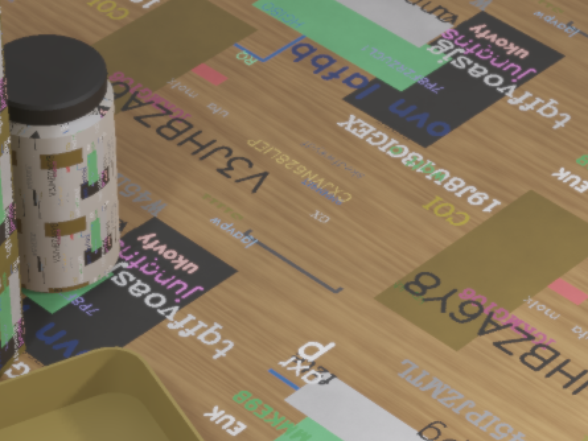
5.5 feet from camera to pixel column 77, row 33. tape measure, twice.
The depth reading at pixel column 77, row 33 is 5.5 feet.
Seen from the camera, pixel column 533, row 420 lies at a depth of 4.7 feet.
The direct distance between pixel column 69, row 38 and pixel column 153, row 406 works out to 0.7 feet.
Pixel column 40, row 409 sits 4.6 feet from the camera.
